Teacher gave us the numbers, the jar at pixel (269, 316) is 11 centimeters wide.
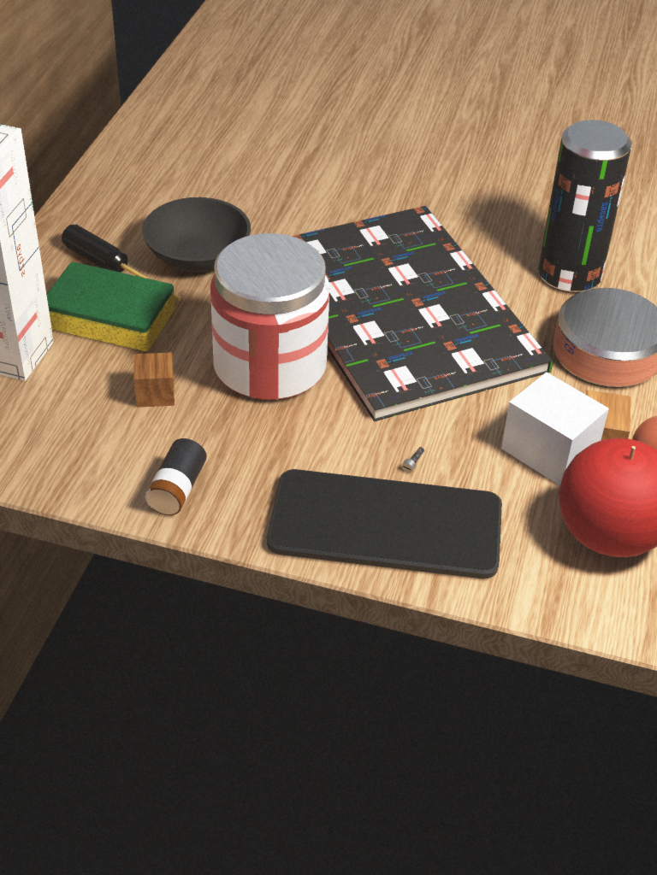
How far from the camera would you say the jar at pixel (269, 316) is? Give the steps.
Actual span = 11.0 cm (as stated)
Edge pixels: (211, 316), (328, 316)
Span in pixels = 328 − 211 = 117 px
Focal length ≈ 1310 px
Distance from the camera = focal length × actual span / span in pixels = 1310 × 11.0 / 117 = 123.2 cm
